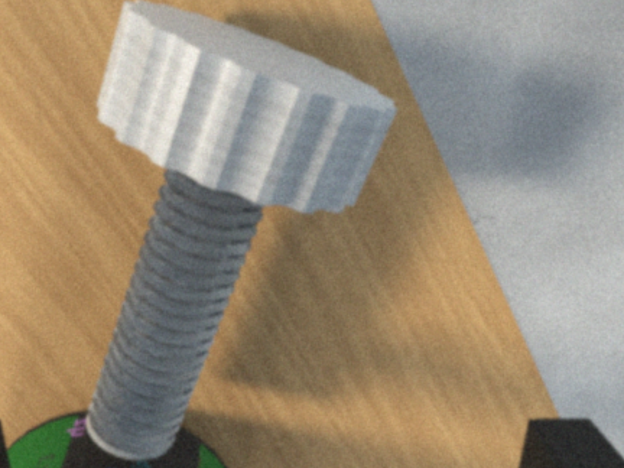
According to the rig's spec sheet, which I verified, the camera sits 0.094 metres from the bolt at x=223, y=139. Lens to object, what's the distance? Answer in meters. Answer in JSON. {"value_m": 0.094}
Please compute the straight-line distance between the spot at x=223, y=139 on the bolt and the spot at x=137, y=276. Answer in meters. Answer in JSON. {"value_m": 0.04}
